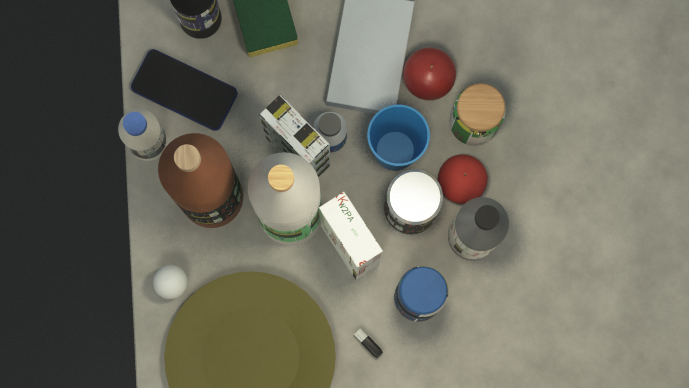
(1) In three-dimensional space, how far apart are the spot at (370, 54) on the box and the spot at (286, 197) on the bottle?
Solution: 1.2 feet
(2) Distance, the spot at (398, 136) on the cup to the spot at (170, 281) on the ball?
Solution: 1.2 feet
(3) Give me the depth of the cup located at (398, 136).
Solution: 6.2 feet
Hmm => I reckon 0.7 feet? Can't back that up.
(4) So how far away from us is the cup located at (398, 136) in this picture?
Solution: 6.2 feet
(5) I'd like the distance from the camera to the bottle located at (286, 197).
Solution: 5.2 feet
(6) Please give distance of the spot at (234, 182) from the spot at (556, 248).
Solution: 1.5 feet
